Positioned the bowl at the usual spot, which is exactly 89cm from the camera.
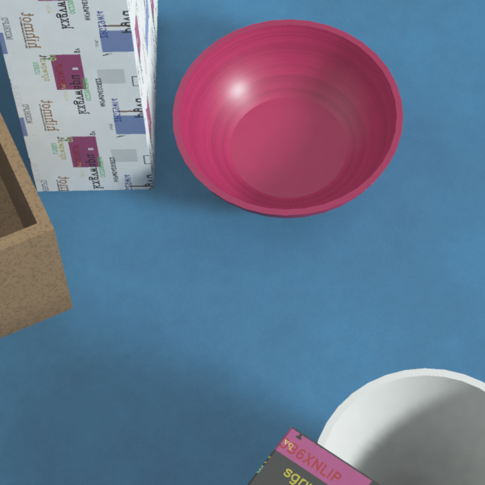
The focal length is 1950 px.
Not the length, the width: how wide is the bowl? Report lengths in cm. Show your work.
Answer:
Depth ~ 89.0 cm (given)
Opposite edges: (173, 118), (402, 118)
Size in the image = 402 - 173 = 229 px
Physical size = depth * size in the image / focal length = 89.0 * 229 / 1950 = 10.5 cm
